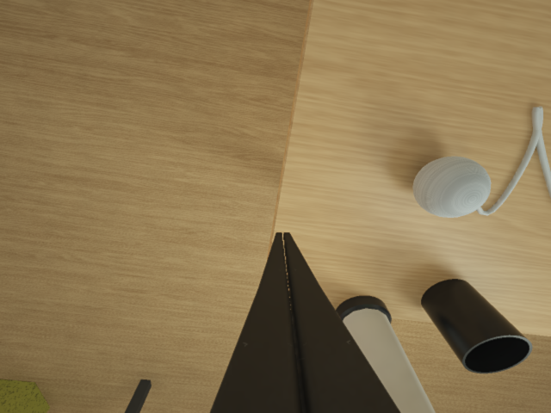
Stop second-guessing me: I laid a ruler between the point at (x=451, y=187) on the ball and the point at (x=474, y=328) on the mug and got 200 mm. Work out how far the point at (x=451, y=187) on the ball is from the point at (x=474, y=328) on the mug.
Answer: 200 mm
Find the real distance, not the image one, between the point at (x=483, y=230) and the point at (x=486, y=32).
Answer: around 234 mm
